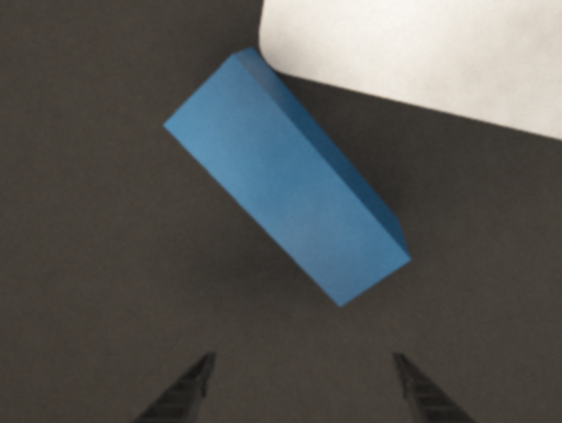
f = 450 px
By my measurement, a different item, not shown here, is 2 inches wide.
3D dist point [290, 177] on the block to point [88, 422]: 11 inches.
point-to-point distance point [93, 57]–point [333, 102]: 5 inches.
